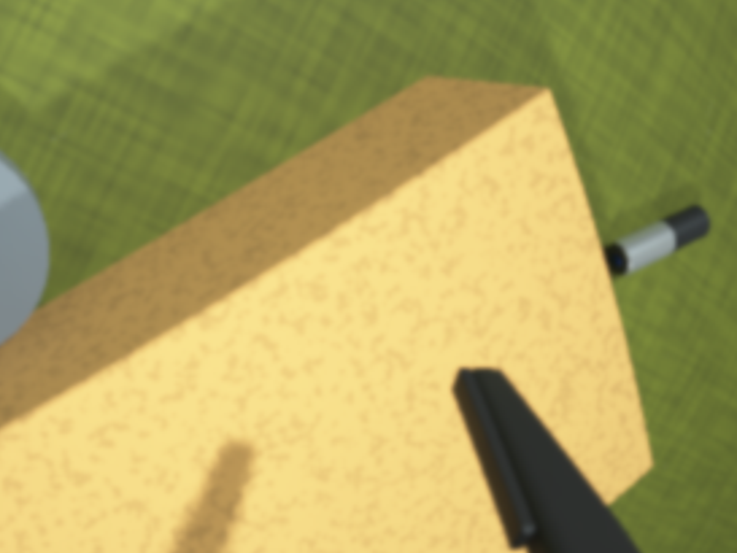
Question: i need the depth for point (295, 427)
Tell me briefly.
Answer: About 18.6 centimeters from the camera.

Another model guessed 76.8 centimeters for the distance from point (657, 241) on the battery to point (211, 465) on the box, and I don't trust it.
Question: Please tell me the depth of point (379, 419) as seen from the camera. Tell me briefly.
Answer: That's 19.6 centimeters.

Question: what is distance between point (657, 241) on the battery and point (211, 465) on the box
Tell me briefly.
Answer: 19.9 centimeters

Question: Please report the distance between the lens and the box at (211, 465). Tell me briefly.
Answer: 17.9 centimeters or so.

